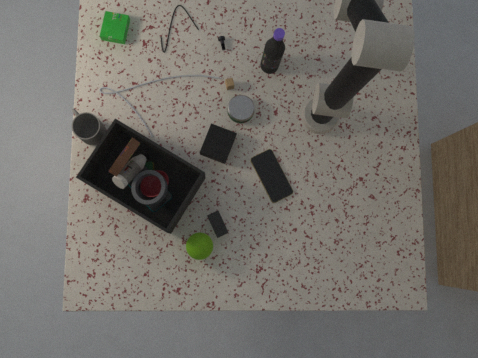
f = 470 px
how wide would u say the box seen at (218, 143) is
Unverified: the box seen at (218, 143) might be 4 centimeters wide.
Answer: 9 centimeters
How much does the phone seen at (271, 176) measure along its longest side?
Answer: 16 centimeters
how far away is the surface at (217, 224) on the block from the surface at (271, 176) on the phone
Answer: 22 centimeters
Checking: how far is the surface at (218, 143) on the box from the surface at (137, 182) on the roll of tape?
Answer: 27 centimeters
